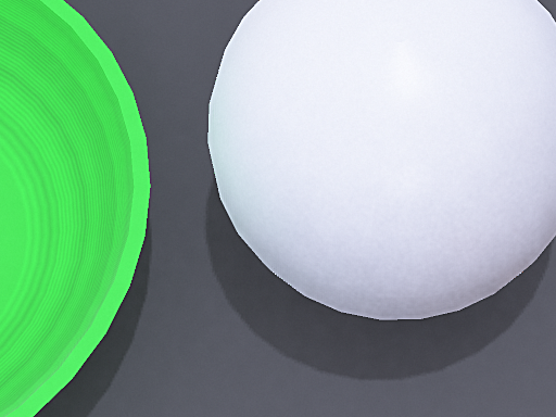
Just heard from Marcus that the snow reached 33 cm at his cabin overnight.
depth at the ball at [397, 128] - 26 cm.
